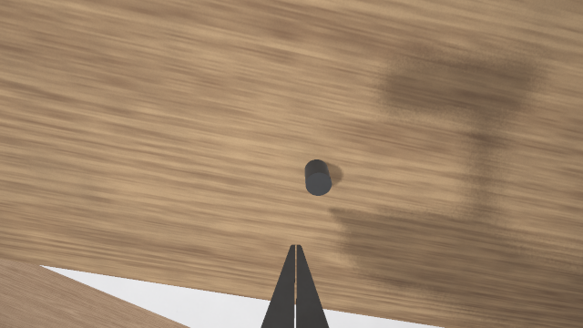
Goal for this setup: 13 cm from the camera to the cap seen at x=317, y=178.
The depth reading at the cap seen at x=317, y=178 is 15 cm.
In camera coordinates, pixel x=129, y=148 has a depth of 16 cm.
